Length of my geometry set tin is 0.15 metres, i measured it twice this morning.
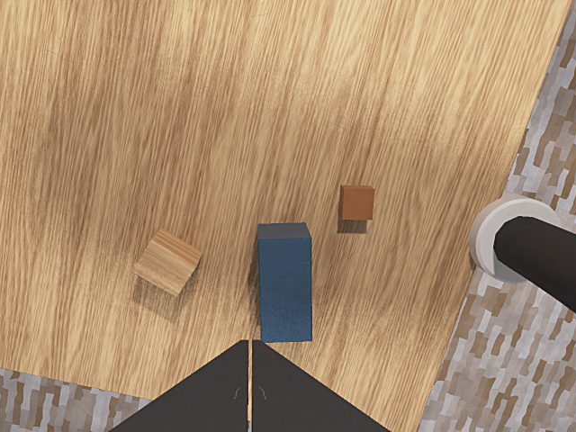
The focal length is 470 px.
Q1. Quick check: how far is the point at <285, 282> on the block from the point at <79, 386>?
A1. Approximately 1.155 metres.

